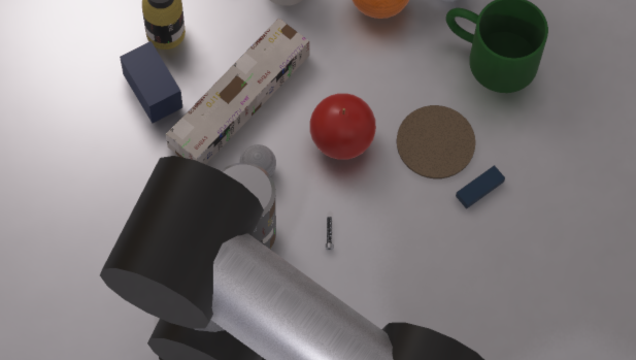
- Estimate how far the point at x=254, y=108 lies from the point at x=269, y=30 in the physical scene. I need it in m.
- 0.09 m
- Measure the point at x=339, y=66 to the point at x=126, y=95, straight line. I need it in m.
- 0.24 m
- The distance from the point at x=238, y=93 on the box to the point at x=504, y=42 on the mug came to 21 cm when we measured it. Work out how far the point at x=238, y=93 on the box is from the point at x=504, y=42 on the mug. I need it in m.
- 0.21 m
